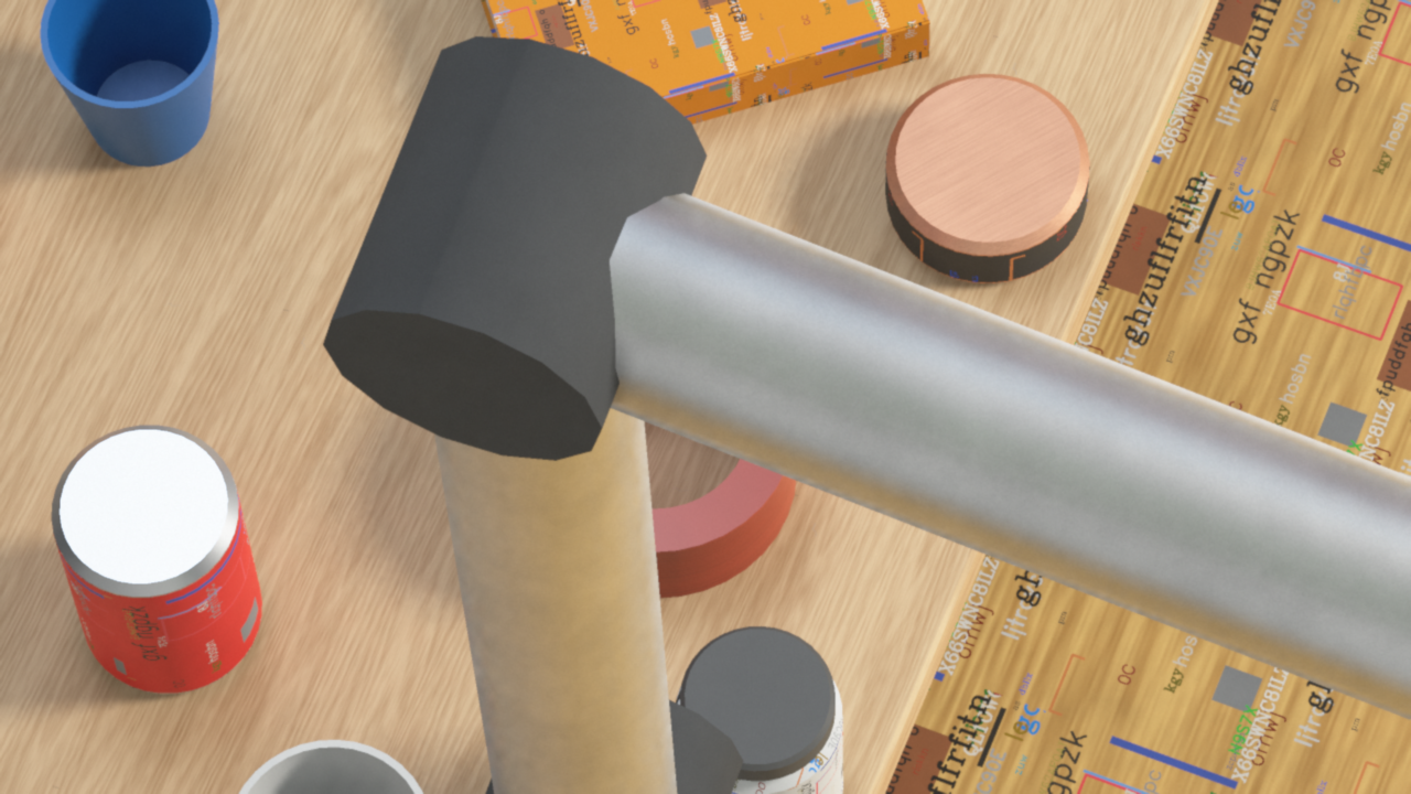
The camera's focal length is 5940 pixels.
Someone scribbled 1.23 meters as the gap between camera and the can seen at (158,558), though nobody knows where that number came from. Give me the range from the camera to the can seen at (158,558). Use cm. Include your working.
True size ~ 7.3 cm
Edges: (69, 586), (246, 532)
Size in pixels = sqrt((246 - 69)**2 + (586 - 532)**2) = 185 px
Depth = focal length * true size / size in pixels = 5940 * 7.3 / 185 = 234.4 cm
